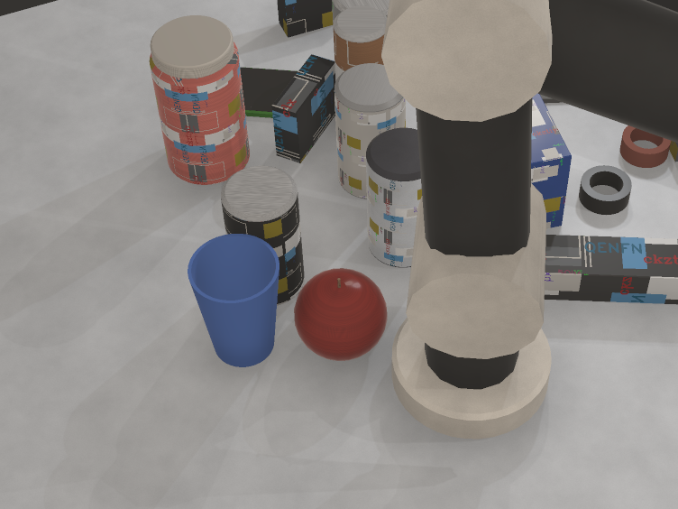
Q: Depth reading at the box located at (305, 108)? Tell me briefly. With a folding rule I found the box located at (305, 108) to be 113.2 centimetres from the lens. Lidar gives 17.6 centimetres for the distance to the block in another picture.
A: It's 113.2 centimetres away.
